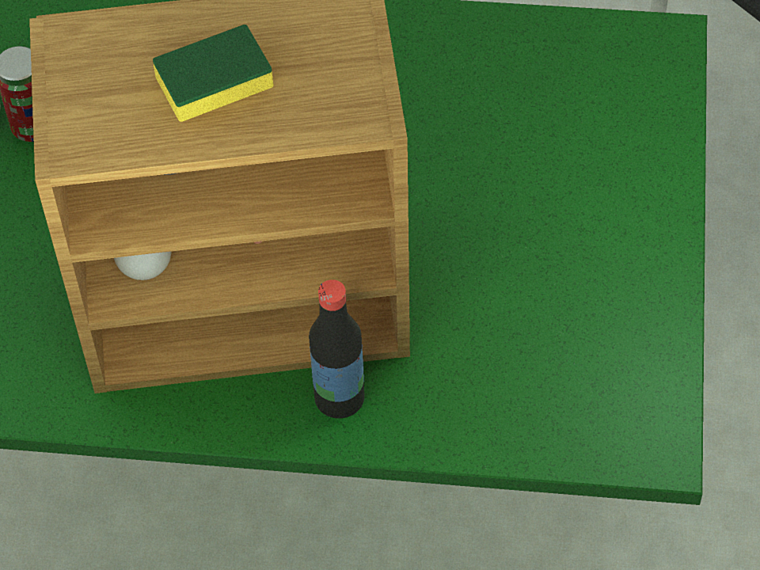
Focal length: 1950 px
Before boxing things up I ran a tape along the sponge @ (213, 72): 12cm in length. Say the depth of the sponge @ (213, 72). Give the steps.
Physical span = 12.0 cm (given)
Edges: (163, 91), (262, 54)
Span in pixels = √((262 − 163)² + (91 − 54)²) = 106 px
Depth = focal length × physical span / span in pixels = 1950 × 12.0 / 106 = 220.8 cm
